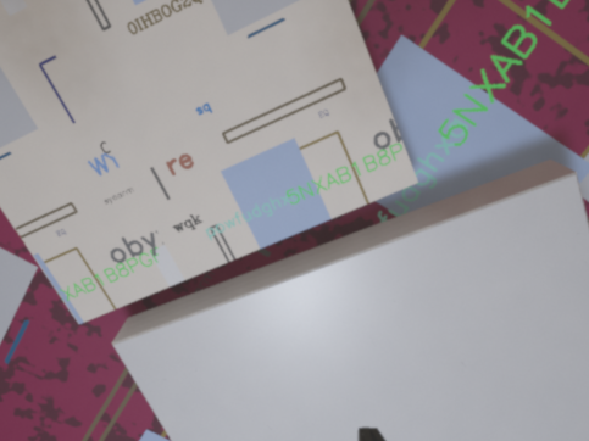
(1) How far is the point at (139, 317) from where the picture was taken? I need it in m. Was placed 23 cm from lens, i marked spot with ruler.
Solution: 0.23 m
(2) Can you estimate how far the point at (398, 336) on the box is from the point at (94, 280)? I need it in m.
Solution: about 0.131 m
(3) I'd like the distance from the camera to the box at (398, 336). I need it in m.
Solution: about 0.211 m
